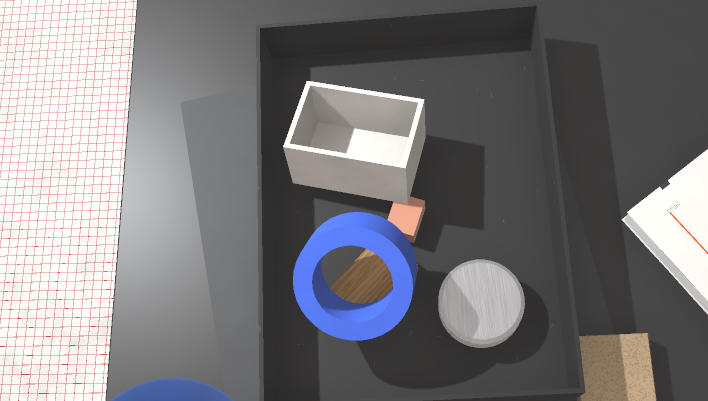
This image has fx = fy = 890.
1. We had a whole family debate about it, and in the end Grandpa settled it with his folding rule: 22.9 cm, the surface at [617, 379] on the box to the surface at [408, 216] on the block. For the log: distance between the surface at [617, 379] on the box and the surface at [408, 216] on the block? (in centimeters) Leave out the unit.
22.9
